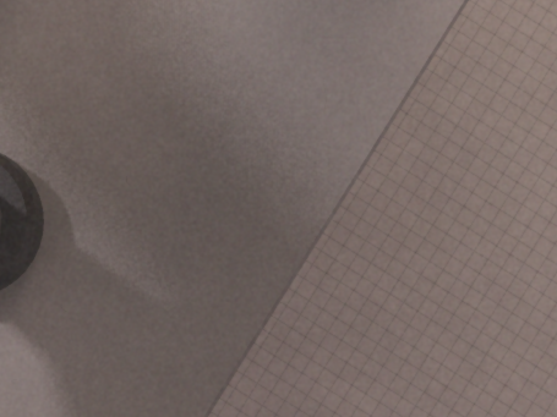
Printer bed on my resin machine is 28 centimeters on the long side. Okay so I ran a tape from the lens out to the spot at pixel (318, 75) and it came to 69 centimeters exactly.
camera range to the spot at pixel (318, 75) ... 69 centimeters
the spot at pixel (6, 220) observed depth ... 66 centimeters
